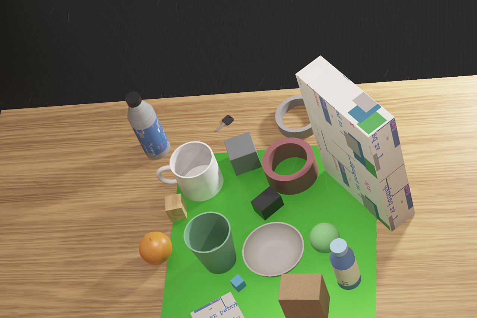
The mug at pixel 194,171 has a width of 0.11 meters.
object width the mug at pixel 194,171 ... 0.11 meters
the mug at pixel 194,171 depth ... 2.22 meters
